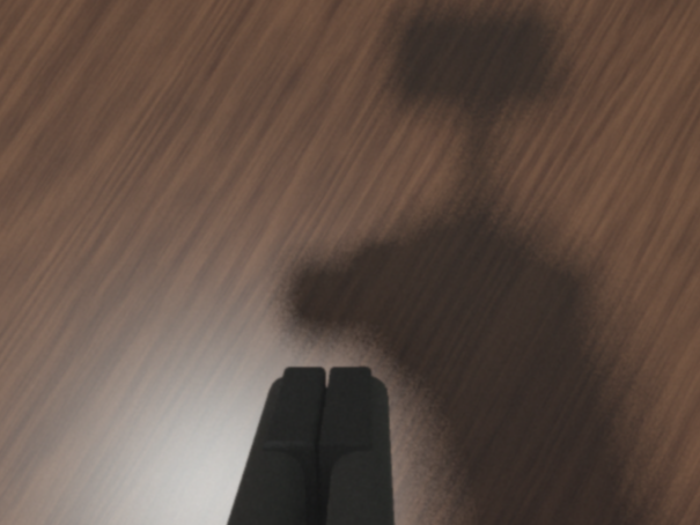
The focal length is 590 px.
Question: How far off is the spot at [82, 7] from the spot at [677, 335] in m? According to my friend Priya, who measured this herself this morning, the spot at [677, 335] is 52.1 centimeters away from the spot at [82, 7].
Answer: 0.521

